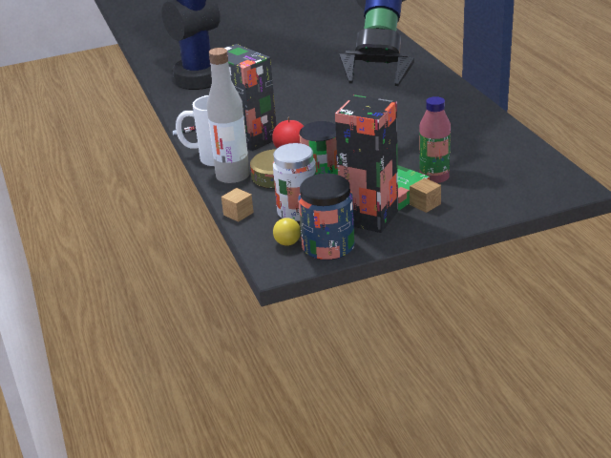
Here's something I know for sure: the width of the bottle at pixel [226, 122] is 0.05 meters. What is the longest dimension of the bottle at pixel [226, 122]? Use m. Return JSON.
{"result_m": 0.21}
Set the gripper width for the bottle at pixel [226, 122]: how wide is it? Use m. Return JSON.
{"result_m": 0.05}
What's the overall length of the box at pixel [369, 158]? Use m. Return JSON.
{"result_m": 0.18}
